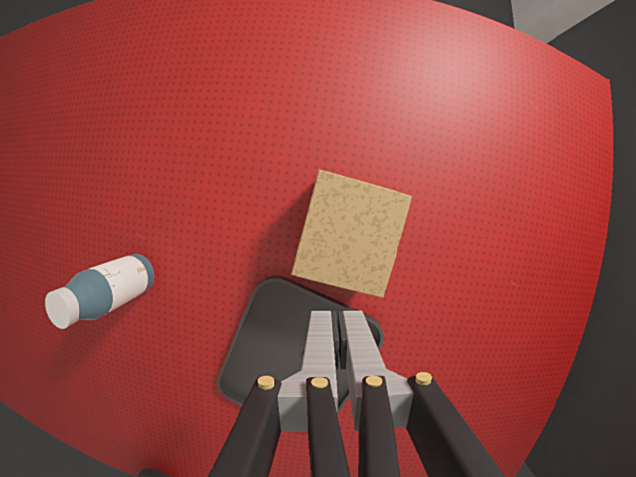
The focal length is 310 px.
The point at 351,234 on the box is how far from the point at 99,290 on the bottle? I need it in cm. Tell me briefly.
About 21.3 centimetres.
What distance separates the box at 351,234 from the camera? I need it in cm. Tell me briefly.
I'd say 22.7 centimetres.
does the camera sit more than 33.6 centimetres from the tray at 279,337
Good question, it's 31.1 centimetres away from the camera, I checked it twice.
No
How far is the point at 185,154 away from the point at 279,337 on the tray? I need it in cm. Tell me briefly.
21.4 centimetres
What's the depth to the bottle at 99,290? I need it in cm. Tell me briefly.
The camera is 21.2 centimetres from the bottle at 99,290.
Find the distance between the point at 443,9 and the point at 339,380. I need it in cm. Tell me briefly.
I get 43.9 centimetres.
